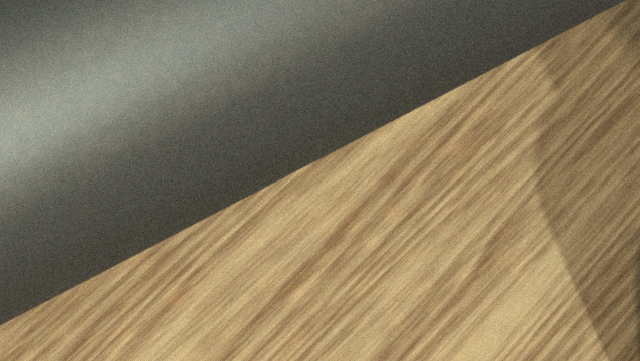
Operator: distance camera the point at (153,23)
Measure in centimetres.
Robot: It's roughly 13.2cm from the lens.
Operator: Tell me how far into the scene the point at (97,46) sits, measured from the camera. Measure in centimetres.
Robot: That's 13.1cm.
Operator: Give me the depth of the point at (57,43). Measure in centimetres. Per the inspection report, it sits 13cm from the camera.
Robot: Based on your figure, 13cm.
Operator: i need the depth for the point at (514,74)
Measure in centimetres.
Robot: It's 48.6cm away.
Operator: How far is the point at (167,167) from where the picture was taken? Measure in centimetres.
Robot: That's 14cm.
